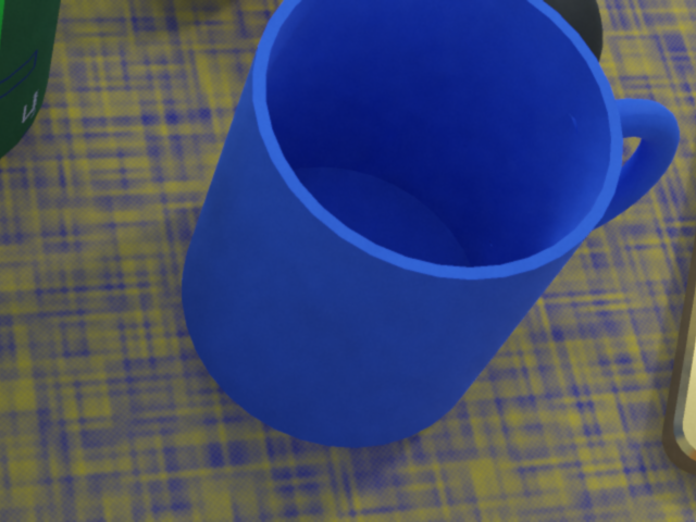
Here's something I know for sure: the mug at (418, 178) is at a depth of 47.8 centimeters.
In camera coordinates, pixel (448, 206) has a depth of 47.7 centimeters.
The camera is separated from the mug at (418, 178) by 47.8 centimeters.
